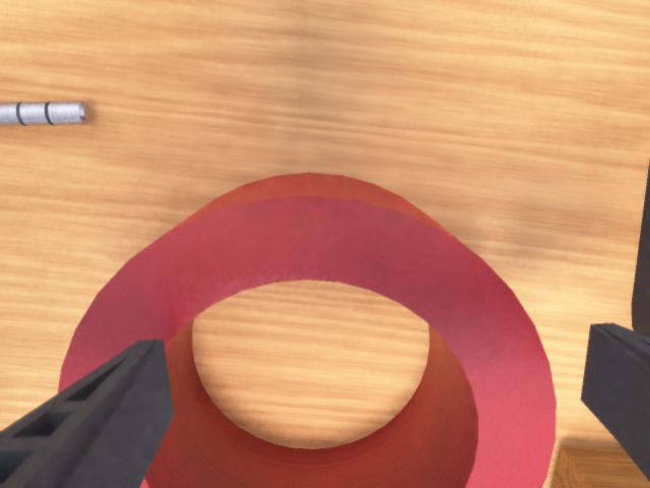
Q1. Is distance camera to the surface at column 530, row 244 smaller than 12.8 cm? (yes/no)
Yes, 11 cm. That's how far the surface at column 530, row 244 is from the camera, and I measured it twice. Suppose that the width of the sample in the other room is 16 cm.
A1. Yes.

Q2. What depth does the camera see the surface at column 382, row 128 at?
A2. Roughly 10.3 cm.

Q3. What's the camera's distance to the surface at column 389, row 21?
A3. Roughly 9.8 cm.

